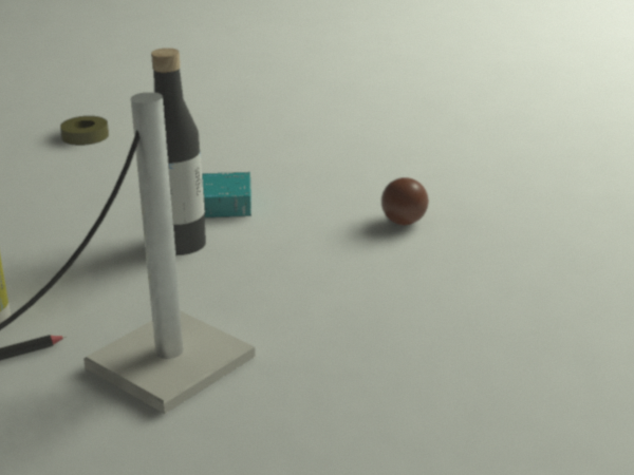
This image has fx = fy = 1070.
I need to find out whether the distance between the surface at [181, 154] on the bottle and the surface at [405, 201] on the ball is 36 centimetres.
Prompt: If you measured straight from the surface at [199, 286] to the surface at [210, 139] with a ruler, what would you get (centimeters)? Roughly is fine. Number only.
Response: 41

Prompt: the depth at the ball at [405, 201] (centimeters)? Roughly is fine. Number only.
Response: 125

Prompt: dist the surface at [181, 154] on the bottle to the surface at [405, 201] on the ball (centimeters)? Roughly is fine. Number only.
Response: 27

